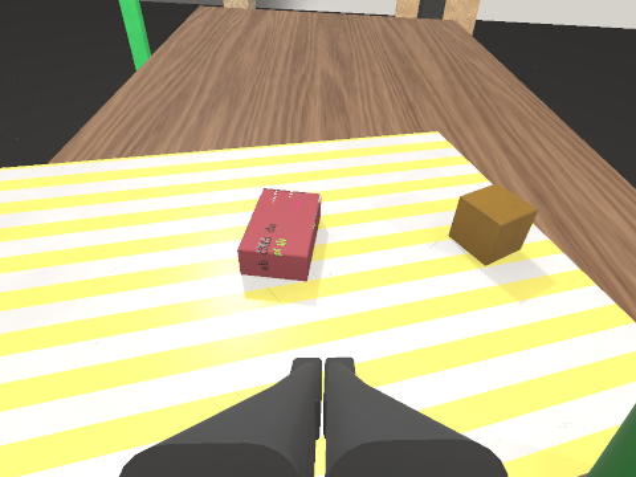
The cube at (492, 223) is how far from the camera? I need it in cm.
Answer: 27.4cm from the camera.
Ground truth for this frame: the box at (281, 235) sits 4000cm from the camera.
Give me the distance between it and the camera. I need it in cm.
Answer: It looks closer to 27.7cm, so I'd double-check that 4000cm.
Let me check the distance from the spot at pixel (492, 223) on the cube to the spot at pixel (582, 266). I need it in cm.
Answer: I'd say 8.7cm.
